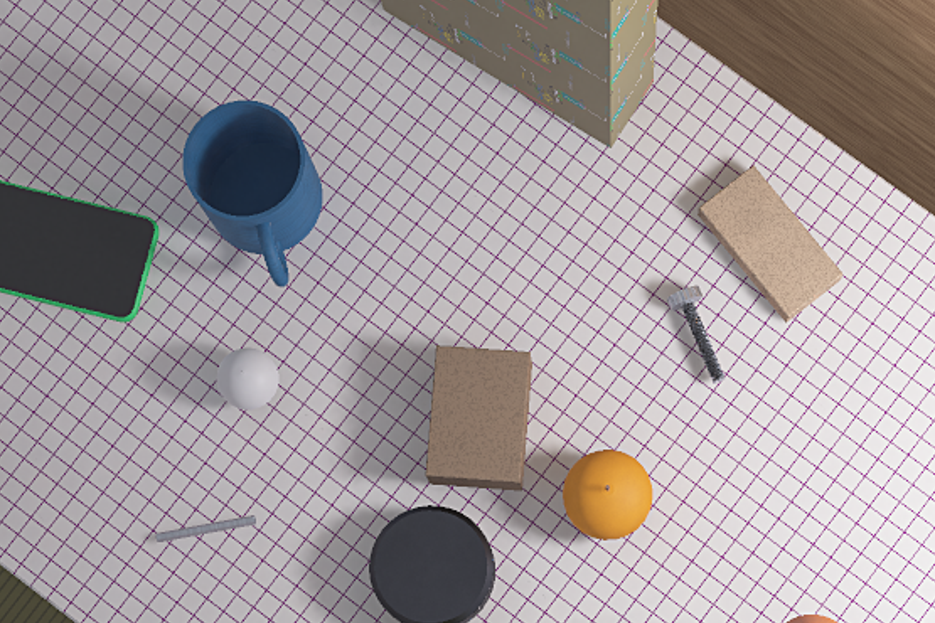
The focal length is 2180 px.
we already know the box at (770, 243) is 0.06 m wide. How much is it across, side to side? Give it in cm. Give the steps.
Actual size ≈ 6.0 cm (as stated)
There's nothing to calculate: the width is 6.0 cm.
